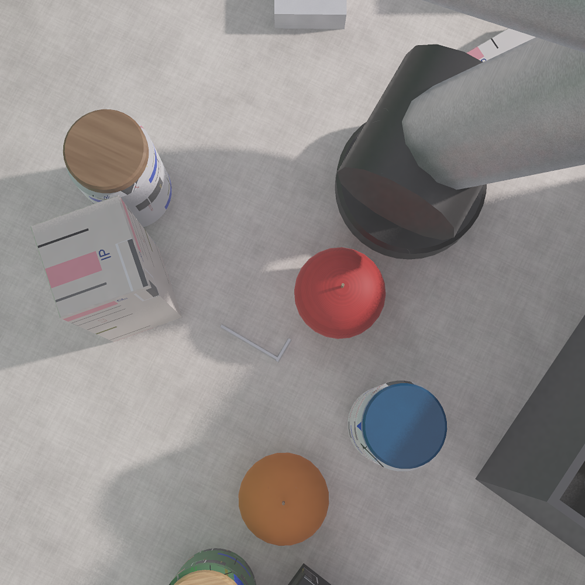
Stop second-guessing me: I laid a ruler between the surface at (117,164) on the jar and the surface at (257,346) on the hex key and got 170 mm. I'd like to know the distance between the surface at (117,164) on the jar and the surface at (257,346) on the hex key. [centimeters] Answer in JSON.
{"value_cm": 17}
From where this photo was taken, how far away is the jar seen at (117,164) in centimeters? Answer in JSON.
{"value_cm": 53.3}
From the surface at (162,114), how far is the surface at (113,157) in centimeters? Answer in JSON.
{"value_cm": 12.6}
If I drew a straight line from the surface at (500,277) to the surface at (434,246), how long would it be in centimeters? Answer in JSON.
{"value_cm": 6.2}
